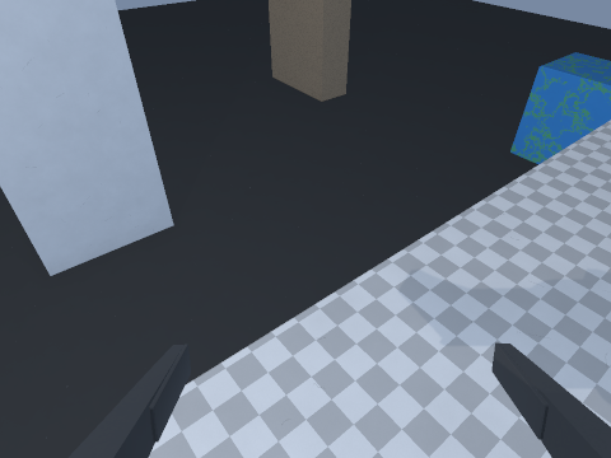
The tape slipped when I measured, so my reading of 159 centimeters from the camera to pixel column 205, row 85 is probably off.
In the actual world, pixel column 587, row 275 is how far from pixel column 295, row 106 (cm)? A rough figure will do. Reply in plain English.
It's about 209 centimeters.
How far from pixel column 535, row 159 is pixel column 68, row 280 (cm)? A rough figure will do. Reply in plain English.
Close to 184 centimeters.
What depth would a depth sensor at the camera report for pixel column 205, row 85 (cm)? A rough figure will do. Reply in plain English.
About 249 centimeters from the camera.
